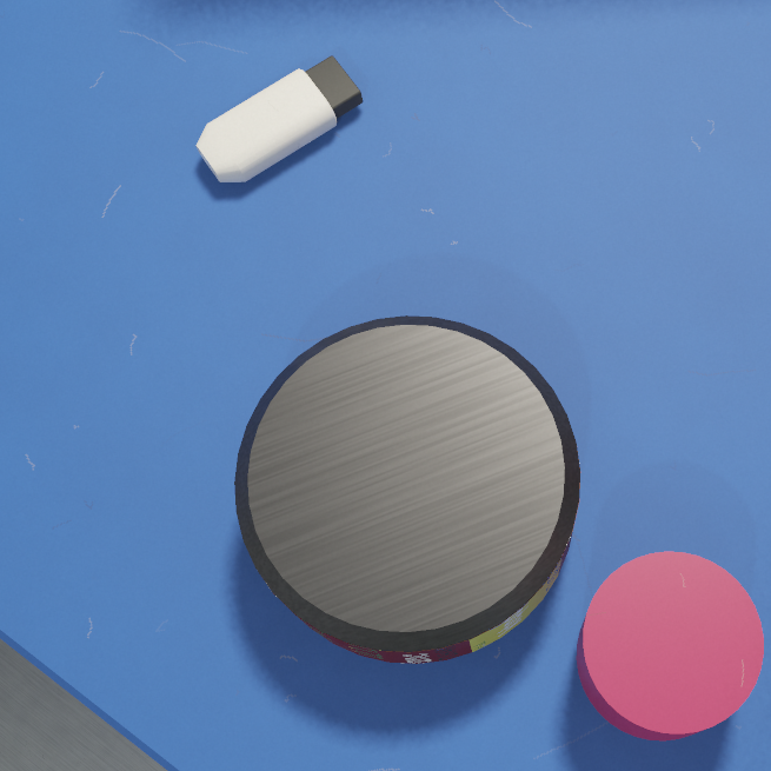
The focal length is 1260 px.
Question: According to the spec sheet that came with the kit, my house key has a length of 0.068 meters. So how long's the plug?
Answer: 0.05 meters.

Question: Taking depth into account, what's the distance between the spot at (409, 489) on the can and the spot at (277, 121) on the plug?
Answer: 0.12 meters.

